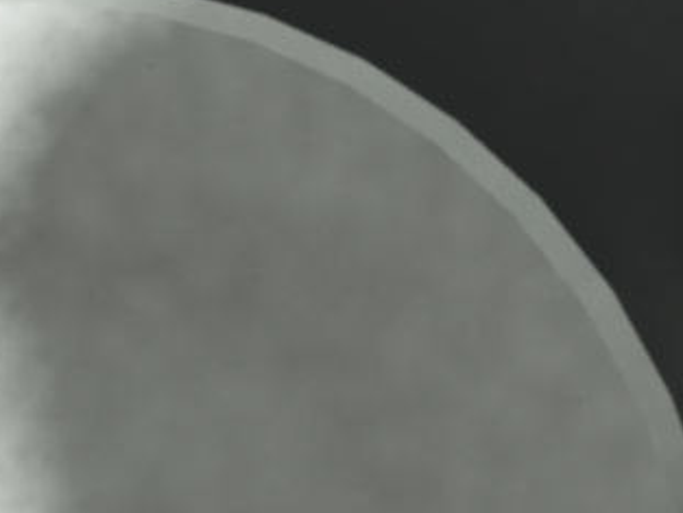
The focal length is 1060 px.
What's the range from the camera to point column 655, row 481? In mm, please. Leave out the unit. 90
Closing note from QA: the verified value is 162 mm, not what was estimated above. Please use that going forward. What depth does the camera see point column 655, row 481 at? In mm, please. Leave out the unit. 162
